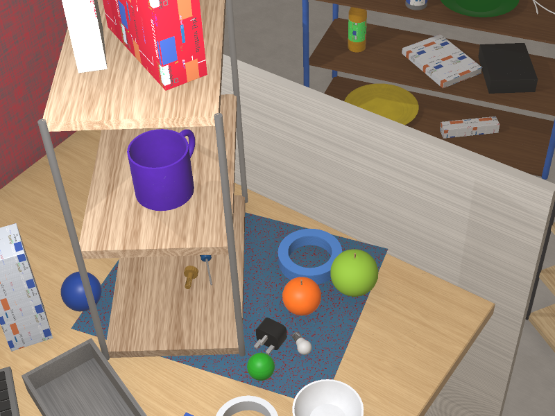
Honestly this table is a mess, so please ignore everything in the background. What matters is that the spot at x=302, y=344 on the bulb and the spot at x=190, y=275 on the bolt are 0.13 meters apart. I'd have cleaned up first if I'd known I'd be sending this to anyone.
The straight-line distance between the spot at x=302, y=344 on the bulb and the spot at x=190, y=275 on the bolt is 0.13 meters.
